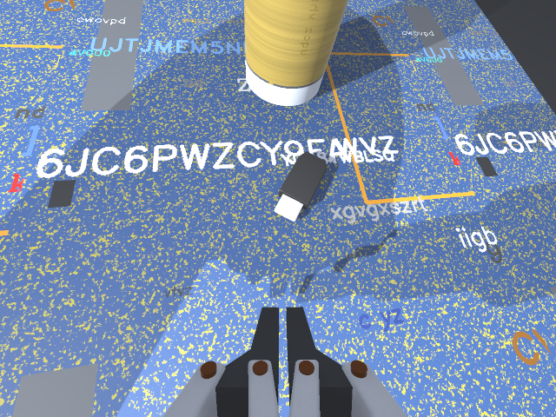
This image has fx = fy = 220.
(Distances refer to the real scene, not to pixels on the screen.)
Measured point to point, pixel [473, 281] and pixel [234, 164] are 6.3 in apart.
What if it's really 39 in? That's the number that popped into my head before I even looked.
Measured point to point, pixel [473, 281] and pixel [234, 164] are 6.3 in apart.
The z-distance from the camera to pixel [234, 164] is 5.6 in.
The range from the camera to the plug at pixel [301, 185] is 5.2 in.
